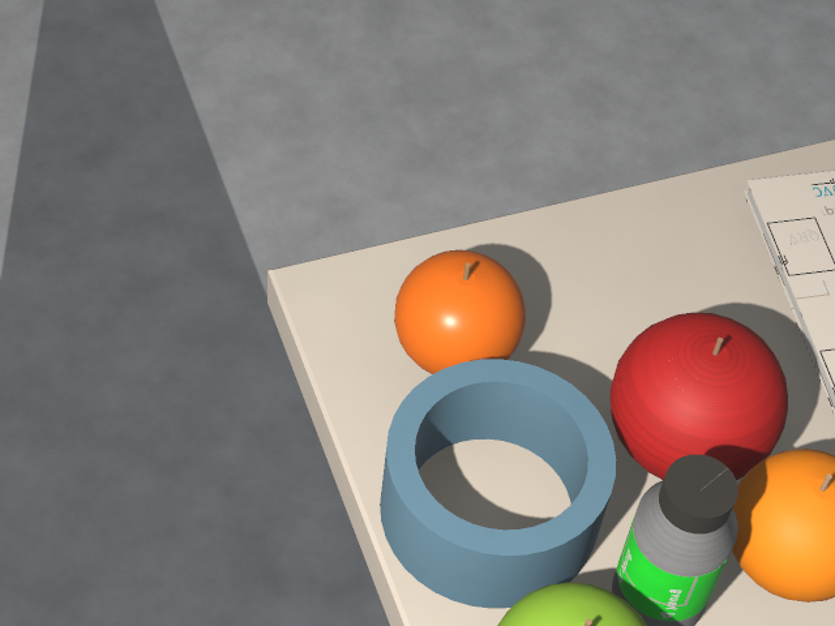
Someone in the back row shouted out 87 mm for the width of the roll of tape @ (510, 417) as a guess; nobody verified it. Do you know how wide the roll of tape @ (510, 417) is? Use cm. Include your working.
Depth ~ 76.1 cm
Edge pixels: (383, 469), (609, 498)
Size in pixels = sqrt((609 - 383)**2 + (498 - 469)**2) = 228 px
Focal length ~ 1770 px
Physical size = depth * size in pixels / focal length = 76.1 * 228 / 1770 = 9.8 cm
